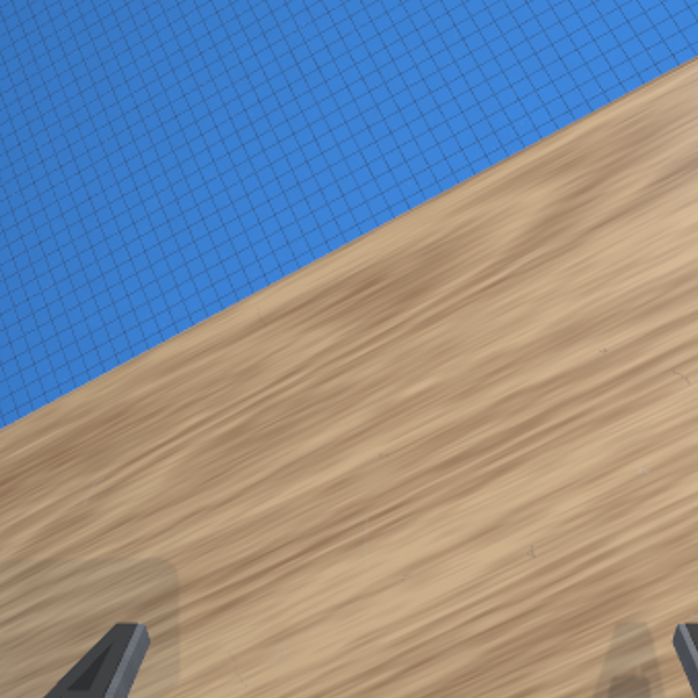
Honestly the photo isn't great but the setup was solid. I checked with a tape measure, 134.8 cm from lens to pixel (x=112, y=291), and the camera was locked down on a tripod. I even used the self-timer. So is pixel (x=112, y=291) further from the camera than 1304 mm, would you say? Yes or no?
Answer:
yes
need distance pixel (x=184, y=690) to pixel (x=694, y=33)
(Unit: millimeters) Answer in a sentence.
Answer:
I get 1358 mm.
